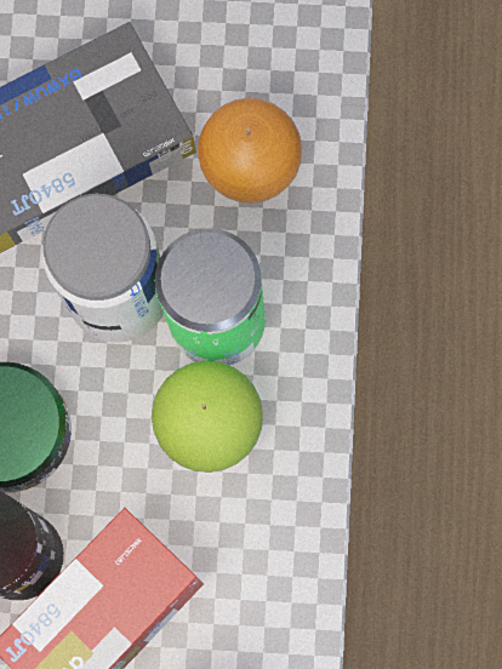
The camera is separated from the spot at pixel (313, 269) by 1120mm.
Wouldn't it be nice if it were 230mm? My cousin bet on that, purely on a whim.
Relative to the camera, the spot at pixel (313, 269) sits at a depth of 1120mm.
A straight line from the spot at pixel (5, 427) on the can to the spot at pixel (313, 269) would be 237mm long.
